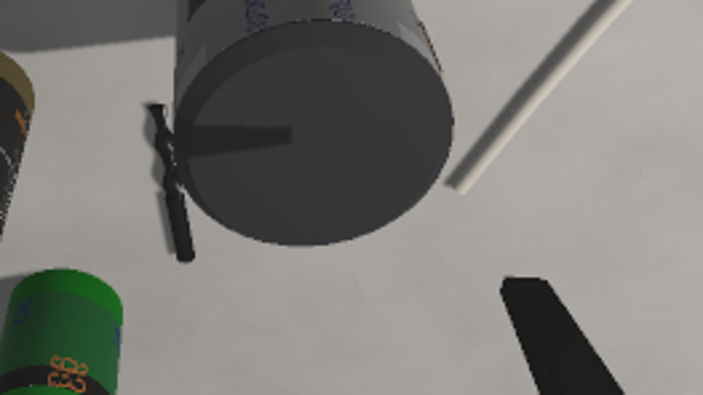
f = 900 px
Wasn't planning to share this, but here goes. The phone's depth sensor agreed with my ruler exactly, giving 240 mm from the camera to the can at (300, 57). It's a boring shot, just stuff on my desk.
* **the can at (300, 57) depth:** 240 mm
